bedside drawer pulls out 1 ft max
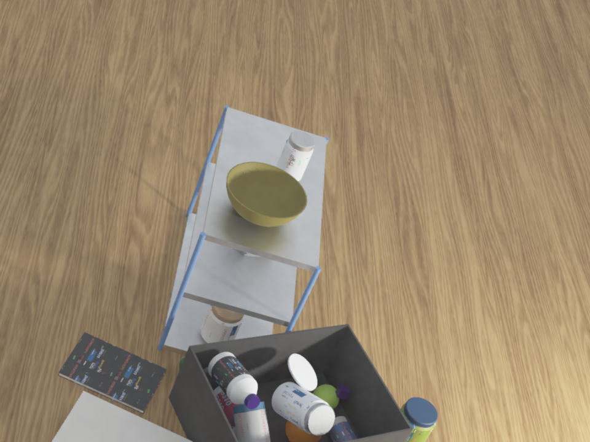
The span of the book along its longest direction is 0.7 ft.
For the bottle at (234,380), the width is 0.2 ft.
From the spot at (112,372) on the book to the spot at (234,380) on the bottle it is 1 ft.
